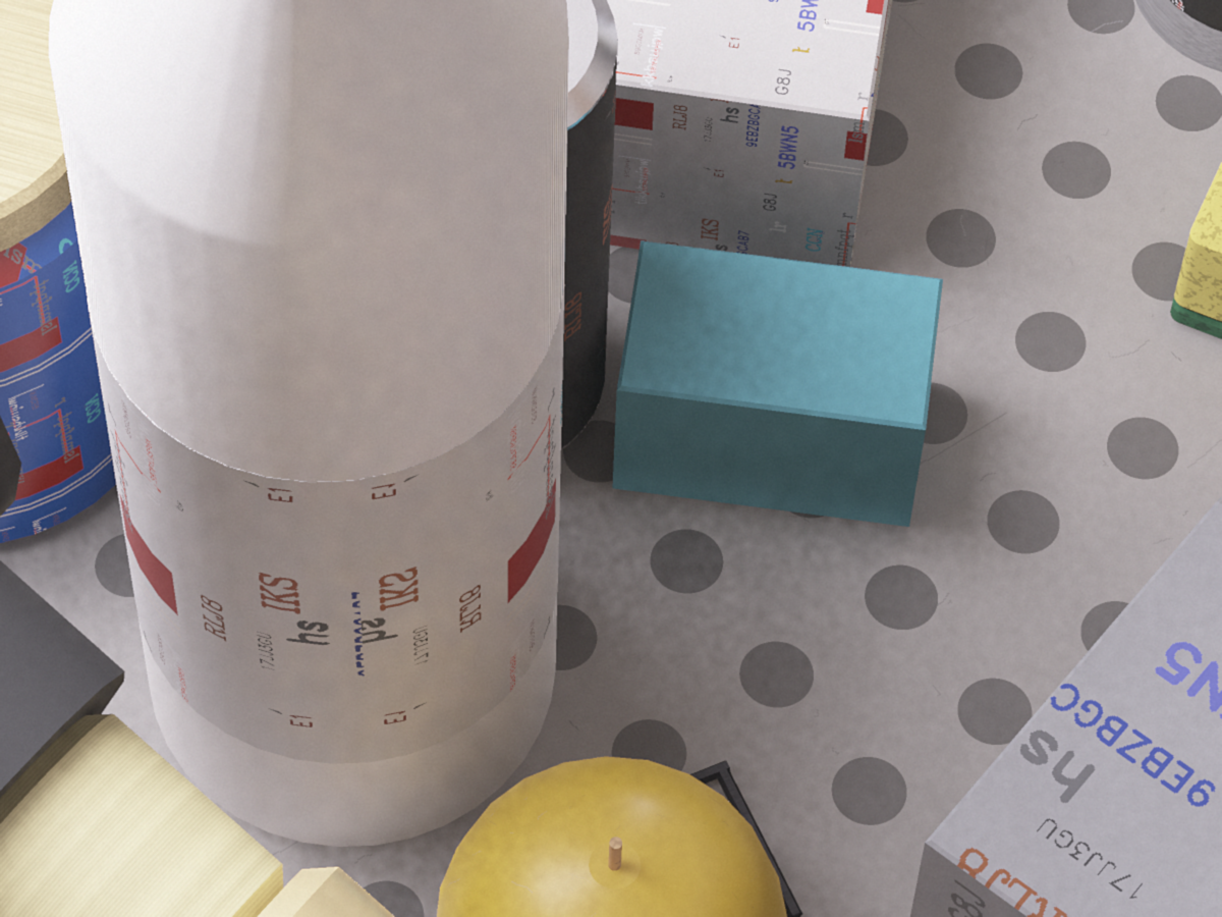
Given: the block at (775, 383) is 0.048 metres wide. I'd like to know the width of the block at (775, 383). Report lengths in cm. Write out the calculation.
Physical span ≈ 4.8 cm (from the question)
No estimate is needed, so the answer is 4.8 cm.
